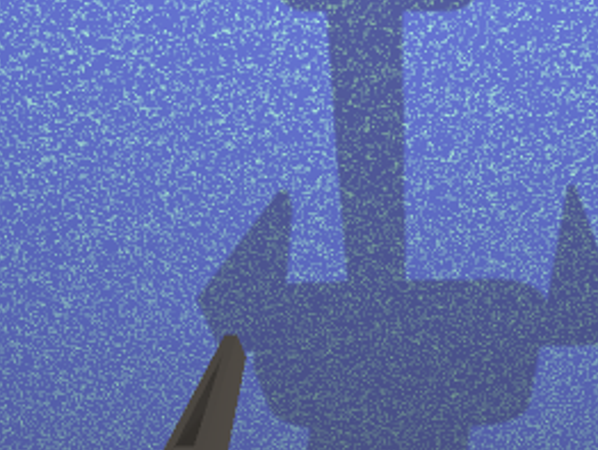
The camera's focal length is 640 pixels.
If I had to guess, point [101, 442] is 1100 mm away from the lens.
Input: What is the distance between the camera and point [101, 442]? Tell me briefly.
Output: Along the camera's viewing axis, point [101, 442] is 404 mm out.
